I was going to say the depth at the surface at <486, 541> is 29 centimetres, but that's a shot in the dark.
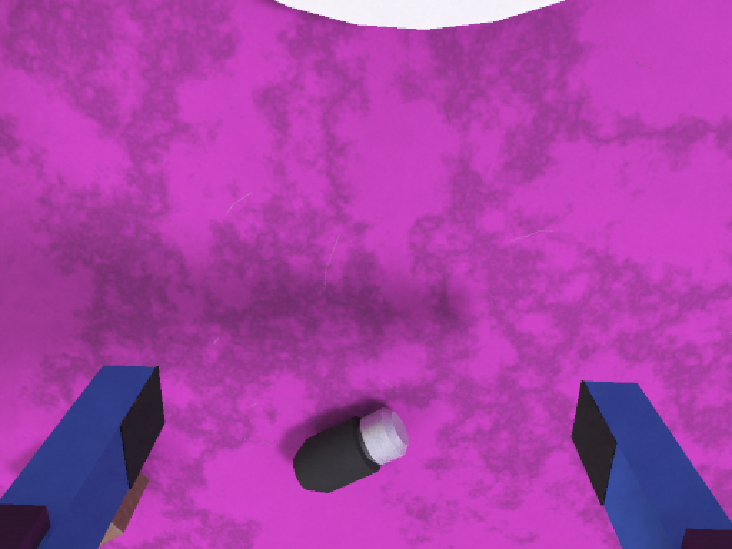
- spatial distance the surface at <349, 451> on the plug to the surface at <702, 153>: 14.9 centimetres
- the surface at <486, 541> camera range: 26.5 centimetres
